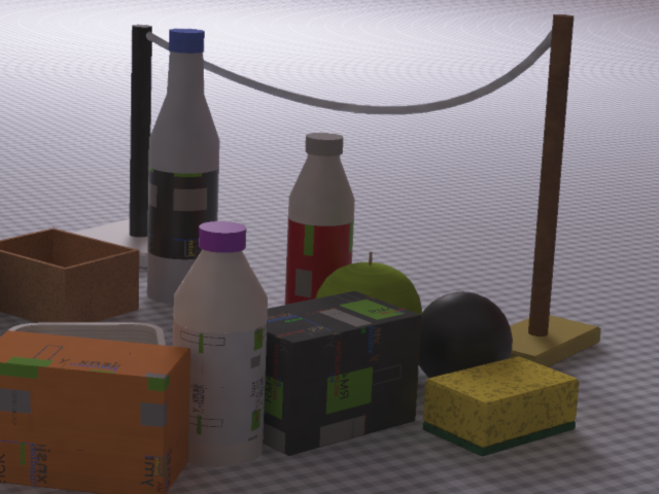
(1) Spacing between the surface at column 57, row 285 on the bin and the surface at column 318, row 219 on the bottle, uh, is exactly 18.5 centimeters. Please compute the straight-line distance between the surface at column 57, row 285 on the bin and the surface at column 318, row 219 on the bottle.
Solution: 18.5 centimeters
